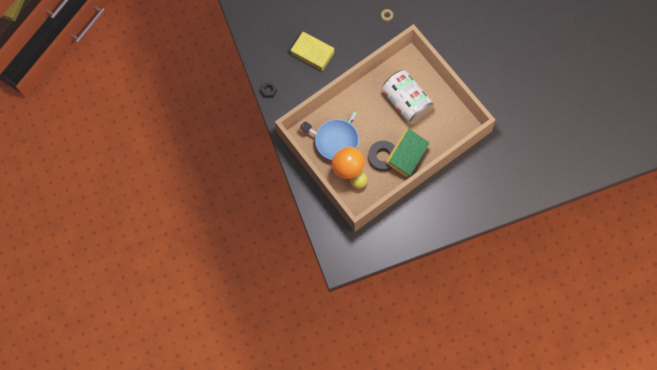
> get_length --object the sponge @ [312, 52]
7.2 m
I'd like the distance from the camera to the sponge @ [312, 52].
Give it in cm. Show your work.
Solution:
7.2 m can't be right, so I'll go by the picture.
True size ~ 9.3 cm
Edge pixels: (295, 42), (329, 61)
Size in the image = sqrt((329 - 295)**2 + (61 - 42)**2) = 39 px
Focal length ~ 1110 px
Distance from the camera = focal length * true size / size in the image = 1110 * 9.3 / 39 = 264.7 cm
